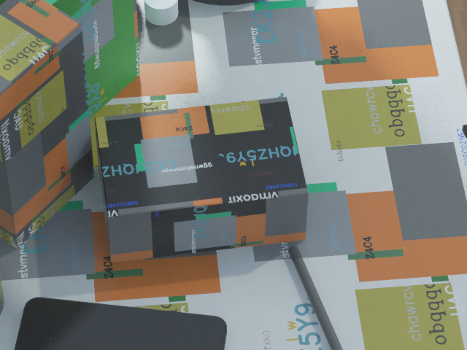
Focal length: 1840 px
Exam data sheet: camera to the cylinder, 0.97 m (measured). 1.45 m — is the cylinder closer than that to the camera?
yep
